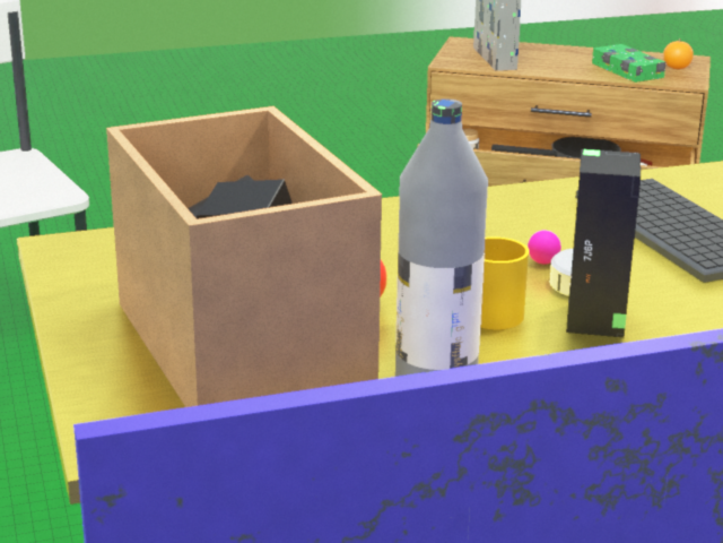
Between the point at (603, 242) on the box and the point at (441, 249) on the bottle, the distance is 0.25m.
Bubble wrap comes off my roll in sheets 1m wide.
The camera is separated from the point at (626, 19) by 6.54m.
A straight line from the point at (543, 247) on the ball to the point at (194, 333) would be 0.55m long.
